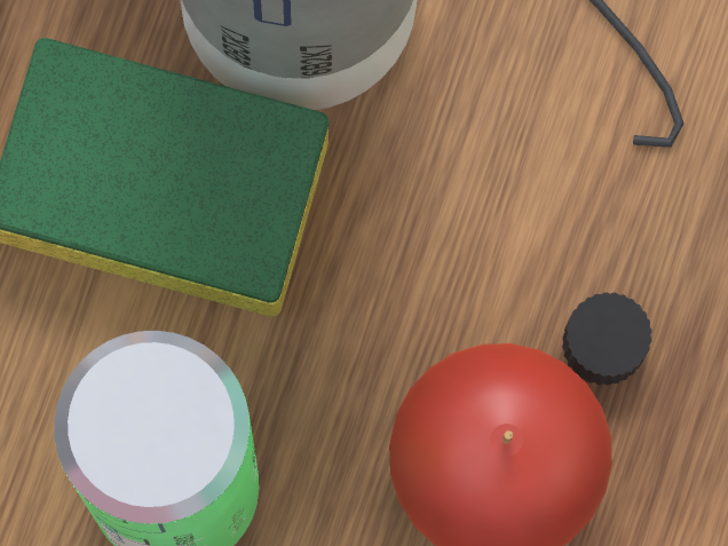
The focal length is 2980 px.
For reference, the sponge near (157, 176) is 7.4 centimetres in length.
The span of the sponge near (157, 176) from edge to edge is 5 centimetres.
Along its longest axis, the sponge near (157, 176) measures 7.4 centimetres.
